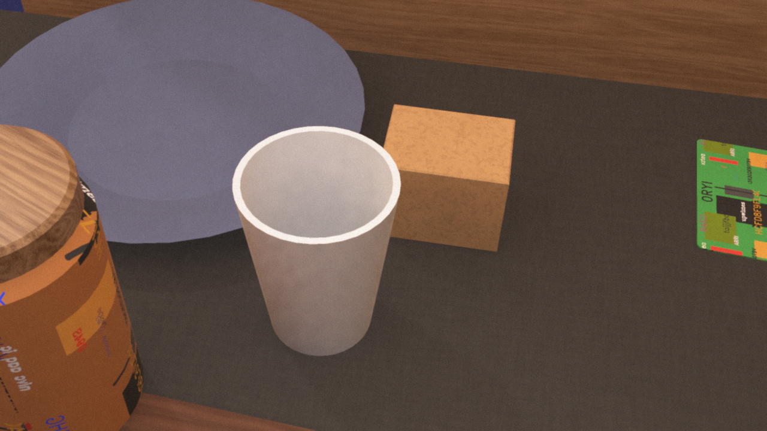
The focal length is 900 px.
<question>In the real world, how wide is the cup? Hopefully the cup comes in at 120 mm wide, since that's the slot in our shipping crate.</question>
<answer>60 mm</answer>
